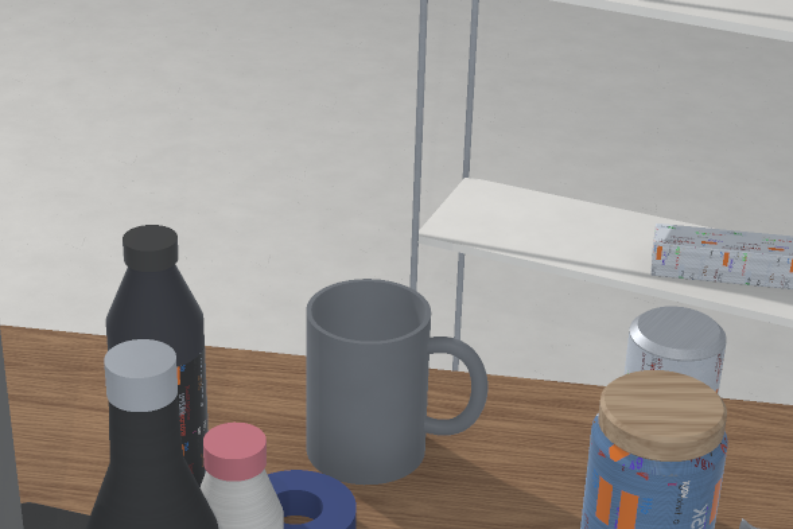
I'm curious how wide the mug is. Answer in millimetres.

107

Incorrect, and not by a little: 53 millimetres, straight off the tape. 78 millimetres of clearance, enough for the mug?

Yes.

